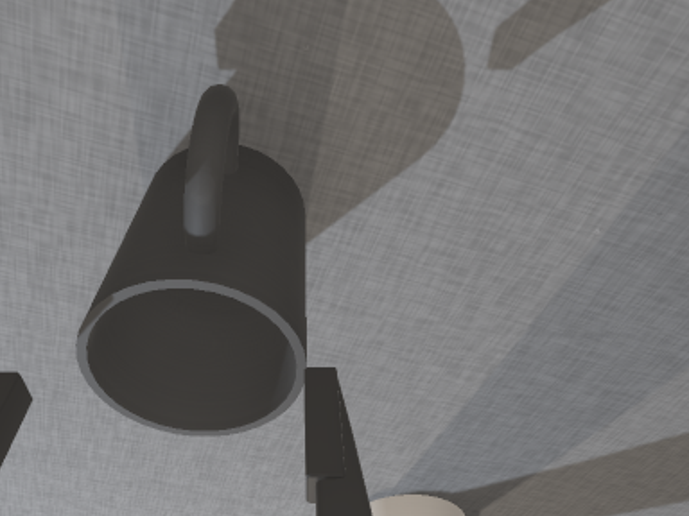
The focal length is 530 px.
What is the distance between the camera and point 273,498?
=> About 35.8 cm.
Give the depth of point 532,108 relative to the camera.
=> About 20.5 cm.
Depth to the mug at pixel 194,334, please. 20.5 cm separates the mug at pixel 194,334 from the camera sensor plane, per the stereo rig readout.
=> 20.5 cm.
